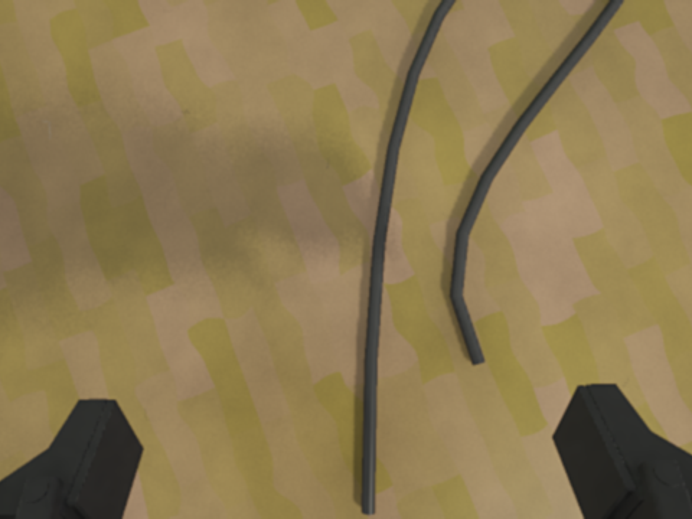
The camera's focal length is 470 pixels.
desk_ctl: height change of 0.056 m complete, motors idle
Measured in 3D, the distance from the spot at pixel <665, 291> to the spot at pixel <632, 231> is 0.027 m.
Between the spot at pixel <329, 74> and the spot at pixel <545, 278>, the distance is 0.123 m.
